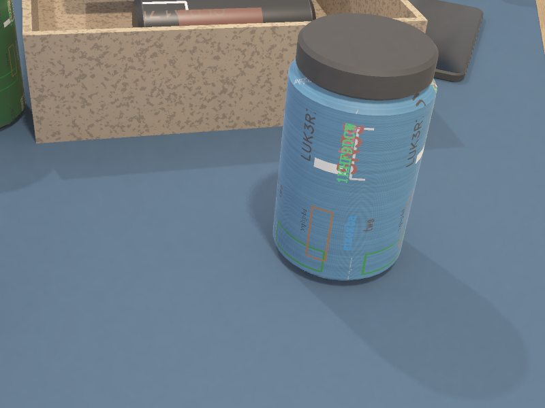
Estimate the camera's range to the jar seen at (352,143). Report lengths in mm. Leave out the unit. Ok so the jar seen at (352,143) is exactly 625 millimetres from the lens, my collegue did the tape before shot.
625
